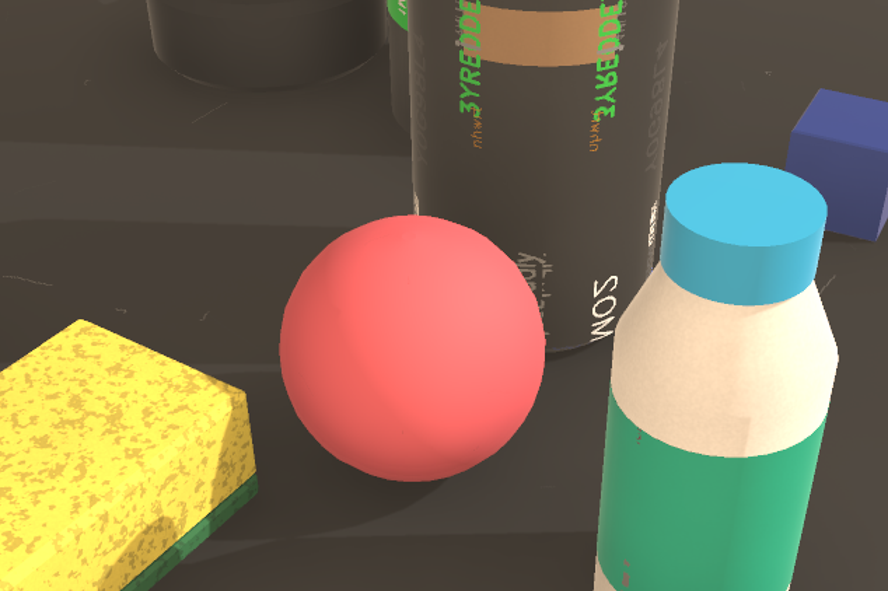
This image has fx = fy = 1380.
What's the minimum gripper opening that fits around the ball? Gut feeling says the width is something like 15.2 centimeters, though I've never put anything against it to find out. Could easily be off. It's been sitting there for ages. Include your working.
Distance ≈ 33.5 cm
Opposite edges: (318, 255), (506, 442)
Size in pixels = √((506 - 318)² + (442 - 255)²) = 265 px
Physical size = distance × size in pixels / focal length = 33.5 × 265 / 1380 = 6.4 cm
